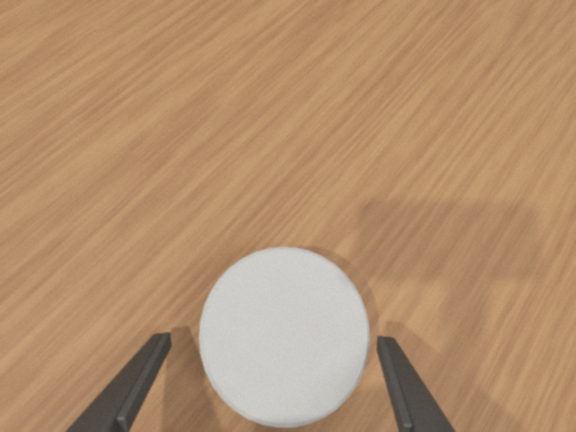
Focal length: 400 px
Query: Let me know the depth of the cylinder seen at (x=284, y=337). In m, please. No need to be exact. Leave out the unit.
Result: 0.13
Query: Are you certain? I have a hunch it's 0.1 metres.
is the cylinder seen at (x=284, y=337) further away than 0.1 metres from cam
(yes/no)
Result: Yes
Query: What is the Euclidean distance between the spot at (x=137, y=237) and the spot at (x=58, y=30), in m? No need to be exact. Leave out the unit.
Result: 0.1
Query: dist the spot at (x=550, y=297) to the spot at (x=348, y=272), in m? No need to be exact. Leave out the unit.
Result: 0.1
